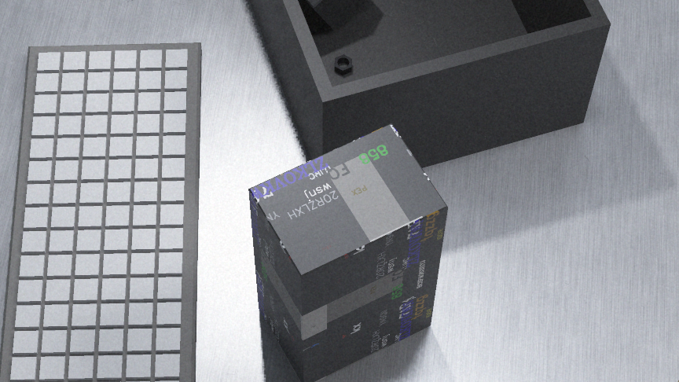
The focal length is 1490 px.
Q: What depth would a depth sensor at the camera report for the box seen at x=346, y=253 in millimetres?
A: About 853 mm.
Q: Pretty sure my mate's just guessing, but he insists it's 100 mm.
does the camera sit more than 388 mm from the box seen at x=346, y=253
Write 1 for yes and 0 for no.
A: 1
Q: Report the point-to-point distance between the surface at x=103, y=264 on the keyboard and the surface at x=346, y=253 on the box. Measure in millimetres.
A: About 230 mm.
